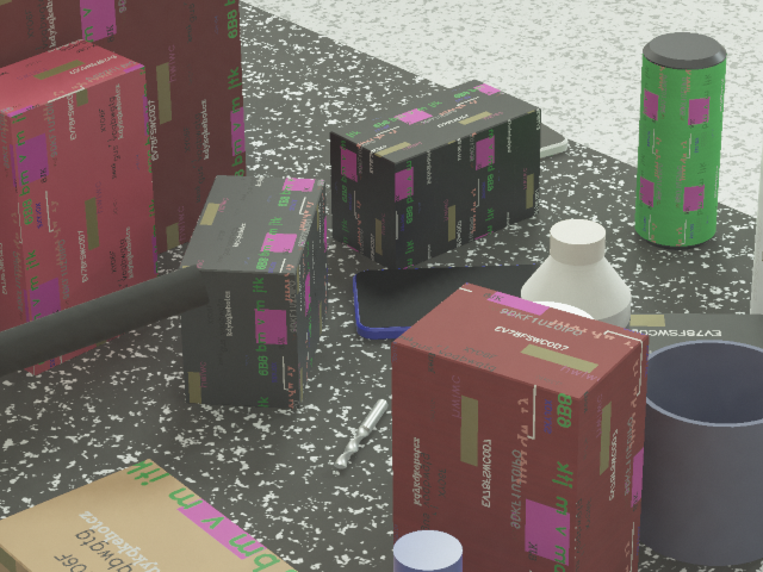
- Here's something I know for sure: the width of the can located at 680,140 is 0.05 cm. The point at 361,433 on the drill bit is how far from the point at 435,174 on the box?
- 0.23 meters
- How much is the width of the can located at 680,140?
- That 0.05 cm doesn't fit this picture. I'd estimate 0.05 meters.
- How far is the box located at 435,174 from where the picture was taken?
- 1.51 meters
